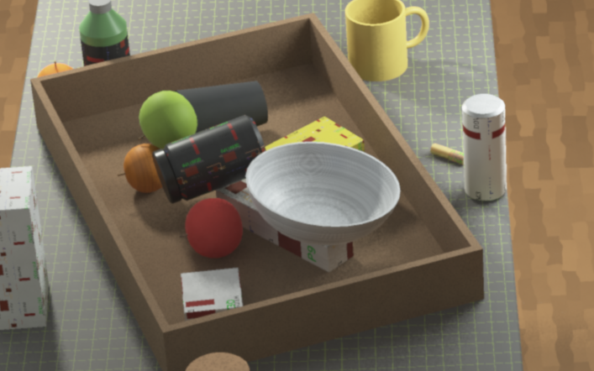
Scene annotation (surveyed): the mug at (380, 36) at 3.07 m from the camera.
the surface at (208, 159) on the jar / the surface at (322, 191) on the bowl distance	0.12 m
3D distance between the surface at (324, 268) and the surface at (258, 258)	0.07 m
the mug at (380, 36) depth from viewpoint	3.07 m
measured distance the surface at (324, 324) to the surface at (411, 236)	0.19 m
